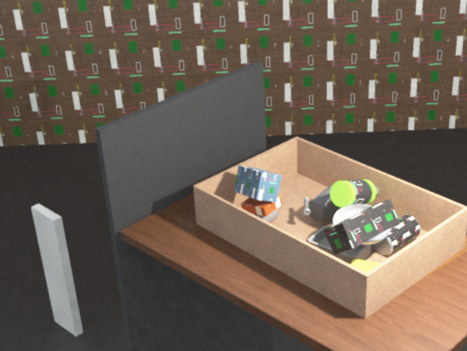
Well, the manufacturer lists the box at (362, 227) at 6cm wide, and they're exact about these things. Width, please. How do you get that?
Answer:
Actual size = 6.0 cm, as given
Answer: 6.0 cm
